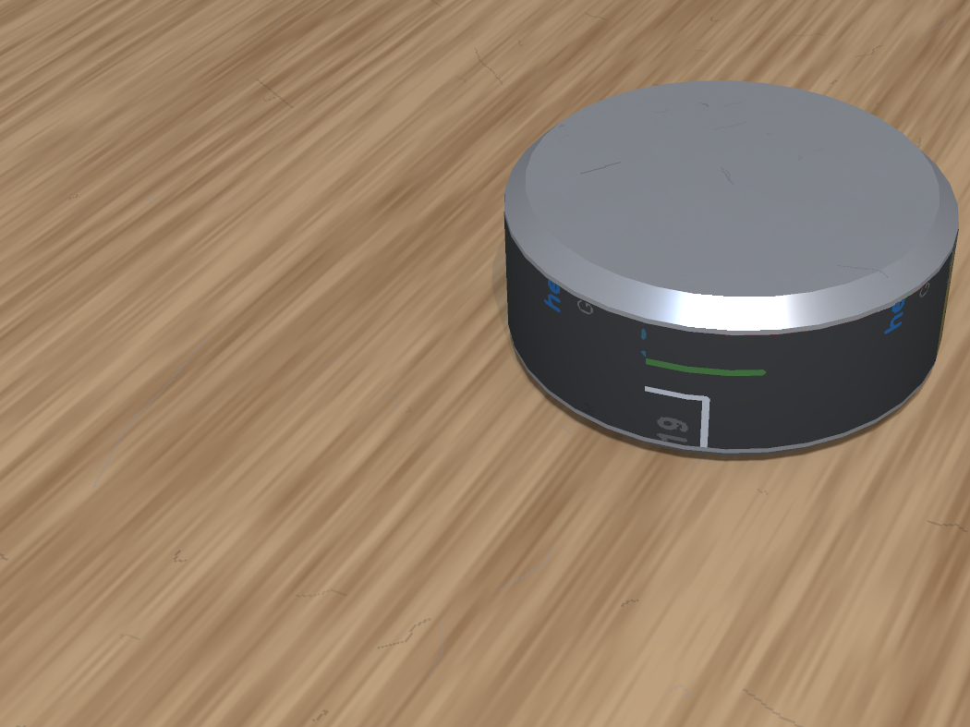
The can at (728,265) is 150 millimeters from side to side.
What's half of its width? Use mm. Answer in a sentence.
That comes to 75 millimeters.

